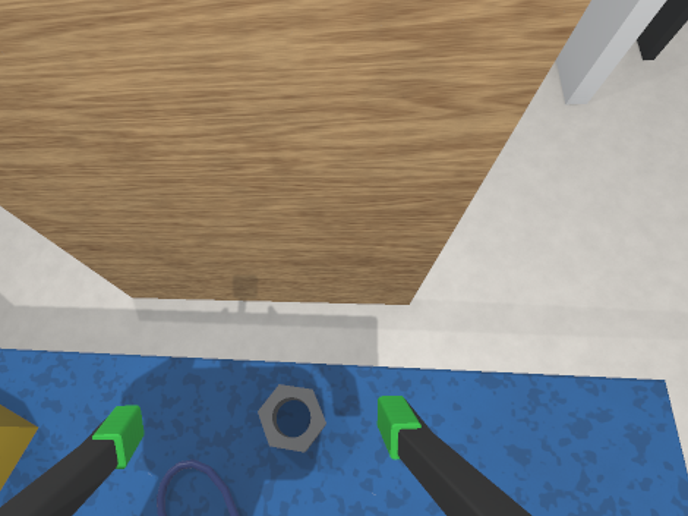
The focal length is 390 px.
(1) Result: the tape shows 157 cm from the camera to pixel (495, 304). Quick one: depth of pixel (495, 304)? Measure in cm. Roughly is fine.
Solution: It's 157 cm away.
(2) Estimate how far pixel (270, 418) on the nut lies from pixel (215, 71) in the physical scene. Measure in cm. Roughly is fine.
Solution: I get 51 cm.
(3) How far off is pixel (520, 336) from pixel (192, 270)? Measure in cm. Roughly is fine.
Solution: It comes to 119 cm.
